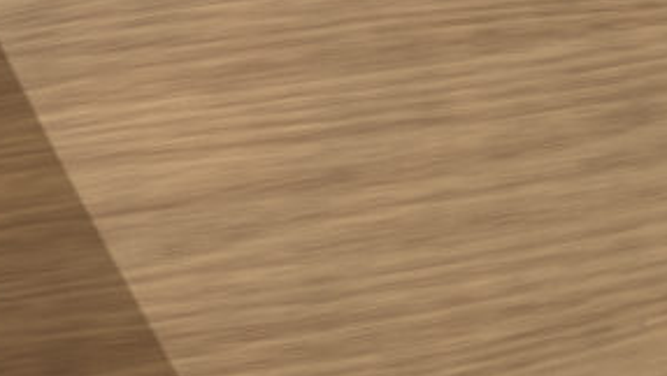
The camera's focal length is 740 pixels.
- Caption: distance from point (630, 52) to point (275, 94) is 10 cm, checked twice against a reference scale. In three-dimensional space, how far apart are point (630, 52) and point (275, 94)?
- The answer is 10 cm.
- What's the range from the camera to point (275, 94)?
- 17.8 cm from the camera.
